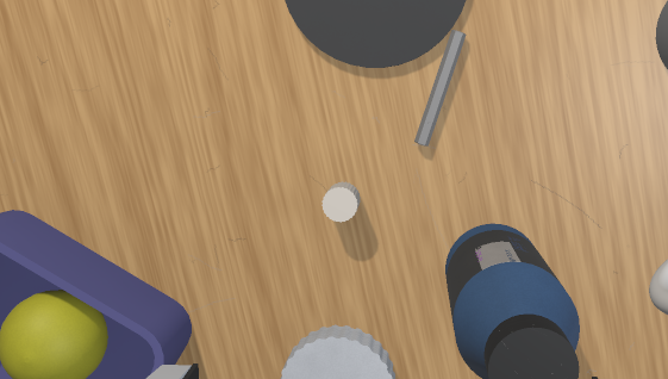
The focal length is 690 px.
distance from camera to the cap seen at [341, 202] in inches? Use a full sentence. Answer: Relative to the camera, the cap seen at [341, 202] sits at a depth of 12.9 in.
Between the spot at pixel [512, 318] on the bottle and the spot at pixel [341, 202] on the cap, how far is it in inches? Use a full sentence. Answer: The spot at pixel [341, 202] on the cap and the spot at pixel [512, 318] on the bottle are 4.7 in apart.
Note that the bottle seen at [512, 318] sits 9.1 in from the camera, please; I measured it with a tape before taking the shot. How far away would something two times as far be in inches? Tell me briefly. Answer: Going by the figure you gave, it's 18.2 in.
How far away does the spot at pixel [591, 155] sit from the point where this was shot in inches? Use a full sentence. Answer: The distance between the lens and the spot at pixel [591, 155] is 12.8 in.
